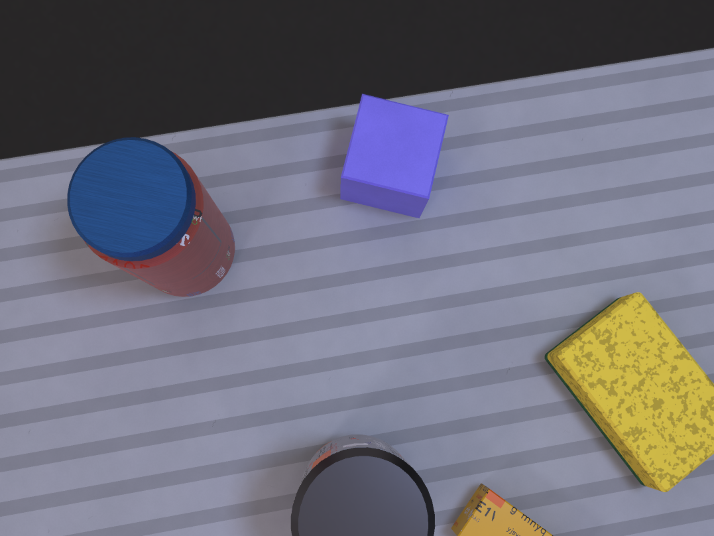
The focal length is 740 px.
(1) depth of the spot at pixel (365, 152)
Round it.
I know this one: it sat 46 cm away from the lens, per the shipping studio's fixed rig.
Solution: 46 cm.
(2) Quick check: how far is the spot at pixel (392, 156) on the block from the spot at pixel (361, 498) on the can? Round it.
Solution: About 21 cm.
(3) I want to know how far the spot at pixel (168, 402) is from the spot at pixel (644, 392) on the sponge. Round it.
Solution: About 31 cm.
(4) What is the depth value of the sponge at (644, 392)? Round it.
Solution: About 46 cm.
